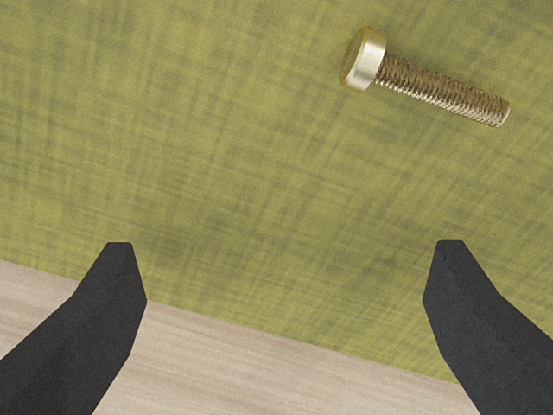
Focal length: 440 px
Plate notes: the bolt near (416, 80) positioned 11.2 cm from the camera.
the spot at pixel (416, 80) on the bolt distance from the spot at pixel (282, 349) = 13.7 cm
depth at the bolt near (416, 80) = 11.2 cm
